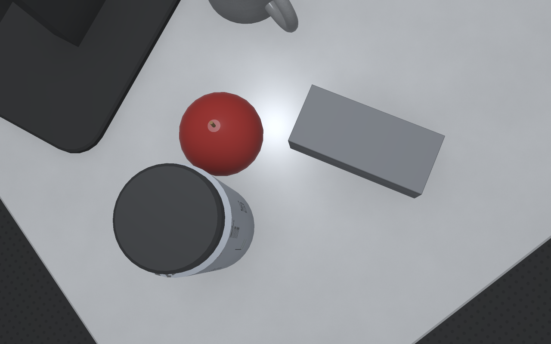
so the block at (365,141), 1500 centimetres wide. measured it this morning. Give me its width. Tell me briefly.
I think there's been a mix-up: it looks like 5.1 centimetres, not 1500 centimetres.
